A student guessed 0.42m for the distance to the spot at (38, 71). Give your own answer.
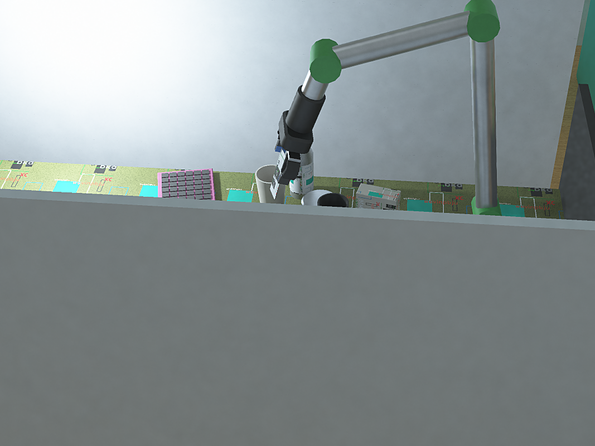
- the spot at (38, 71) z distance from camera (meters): 2.49
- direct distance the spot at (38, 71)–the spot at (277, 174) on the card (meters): 0.92
